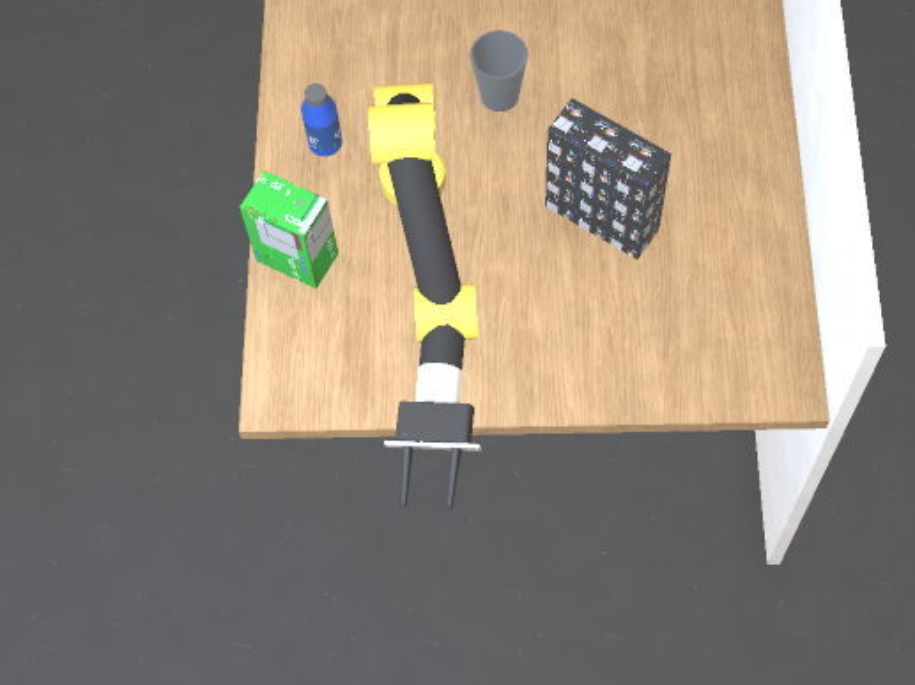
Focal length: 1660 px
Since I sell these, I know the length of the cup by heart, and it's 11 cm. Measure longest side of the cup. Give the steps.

Actual size = 11.0 cm, as given
So the length is 11.0 cm.
